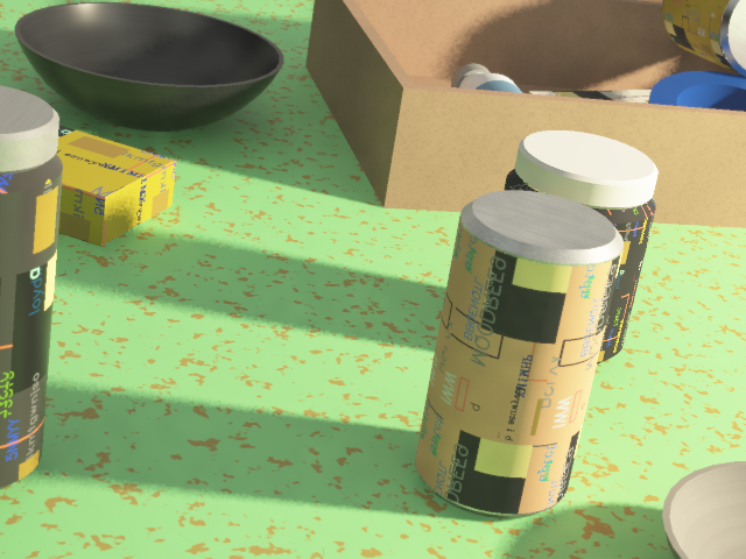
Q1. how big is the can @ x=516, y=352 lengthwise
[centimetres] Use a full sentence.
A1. The span of the can @ x=516, y=352 along its longest direction is 13.3cm.

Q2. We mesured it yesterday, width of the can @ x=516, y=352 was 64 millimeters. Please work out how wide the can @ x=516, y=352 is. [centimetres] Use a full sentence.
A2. The true width of the can @ x=516, y=352 is 6.4cm.

